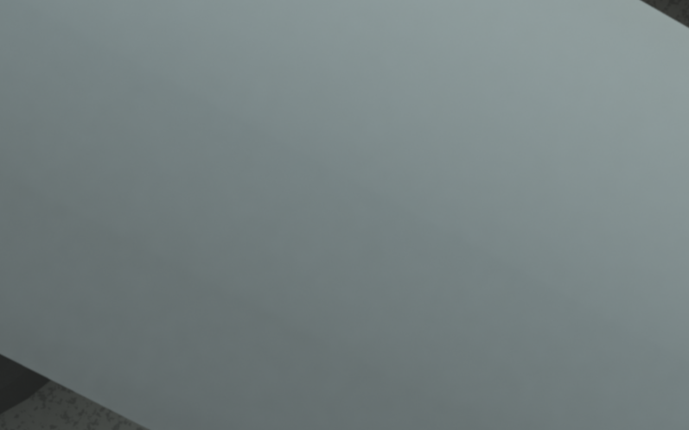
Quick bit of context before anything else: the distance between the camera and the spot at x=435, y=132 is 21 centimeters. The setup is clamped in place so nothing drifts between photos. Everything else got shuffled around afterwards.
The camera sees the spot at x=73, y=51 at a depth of 20 centimeters.
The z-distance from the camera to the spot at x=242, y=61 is 21 centimeters.
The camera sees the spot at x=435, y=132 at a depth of 21 centimeters.
